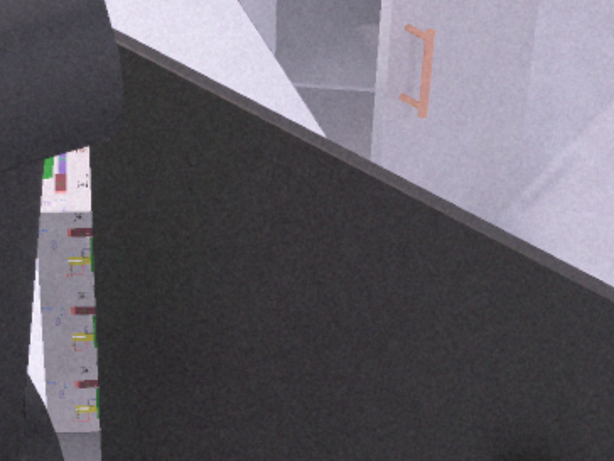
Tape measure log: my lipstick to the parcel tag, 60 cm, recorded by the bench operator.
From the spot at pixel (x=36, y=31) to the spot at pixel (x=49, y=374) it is 58 cm.
